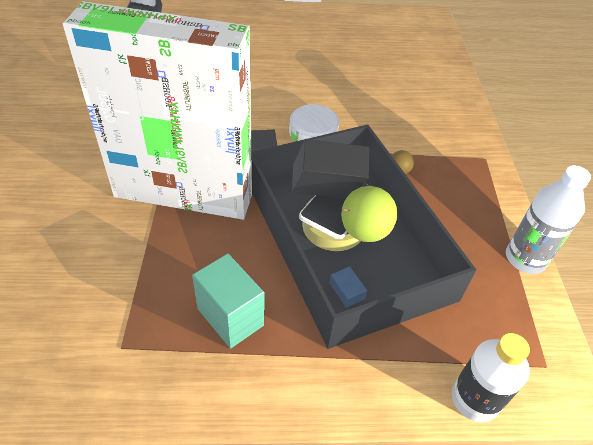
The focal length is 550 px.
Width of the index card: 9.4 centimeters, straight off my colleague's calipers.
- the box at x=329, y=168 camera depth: 71.4 centimeters
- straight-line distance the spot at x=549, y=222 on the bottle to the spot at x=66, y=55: 92.4 centimeters
